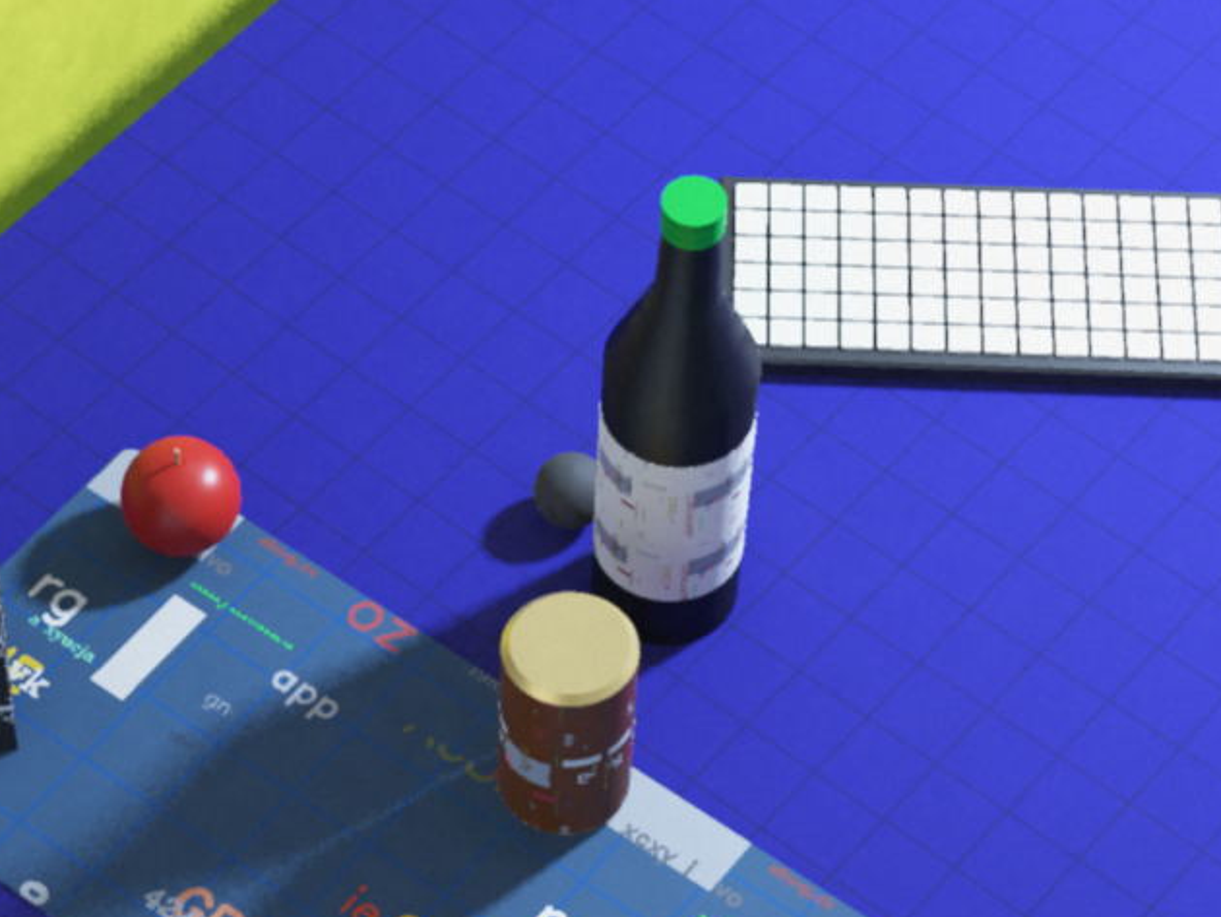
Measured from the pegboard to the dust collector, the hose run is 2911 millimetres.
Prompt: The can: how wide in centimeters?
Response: In reality, the can is 6 cm wide.

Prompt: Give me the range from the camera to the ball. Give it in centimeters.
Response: The distance from the camera to the ball is 213 cm.

